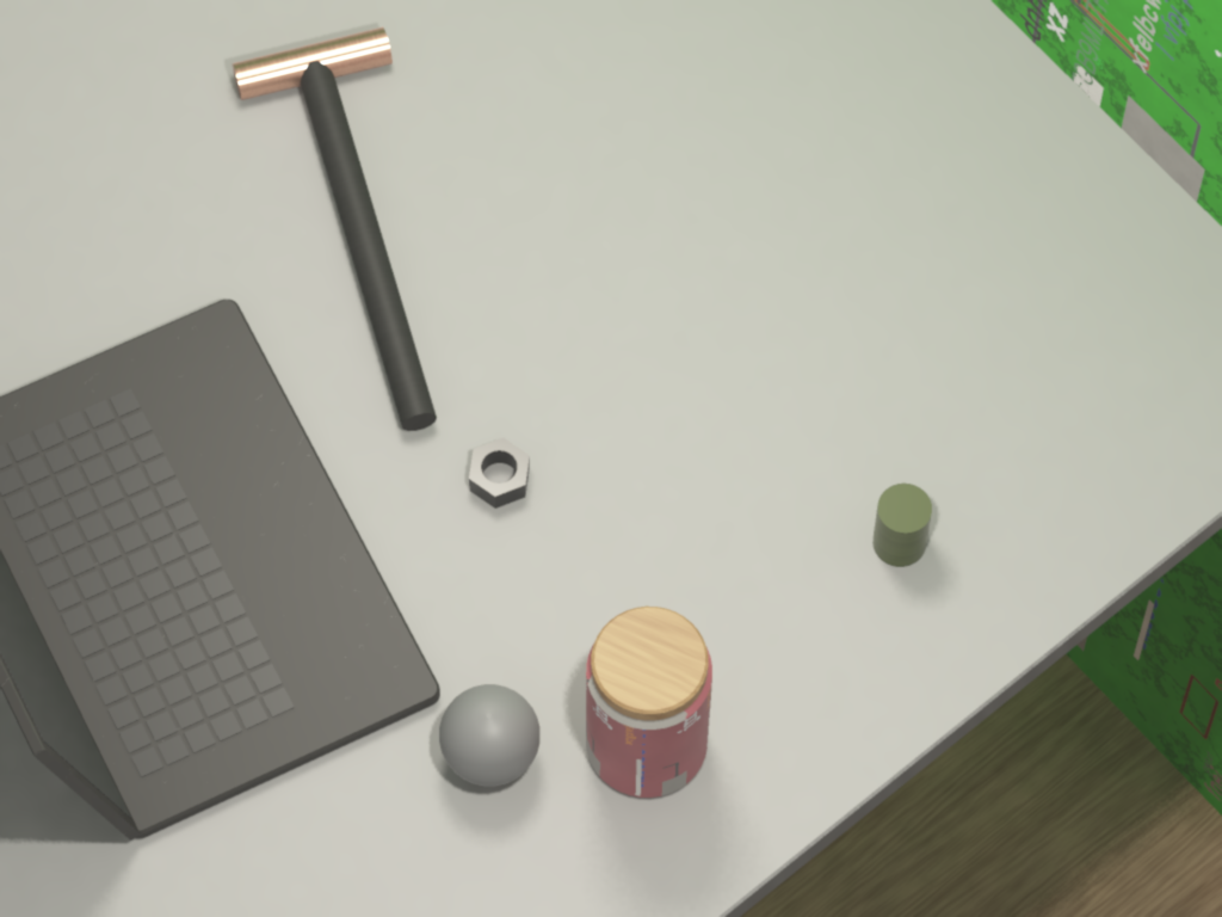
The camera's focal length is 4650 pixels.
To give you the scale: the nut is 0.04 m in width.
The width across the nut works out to 0.04 m.
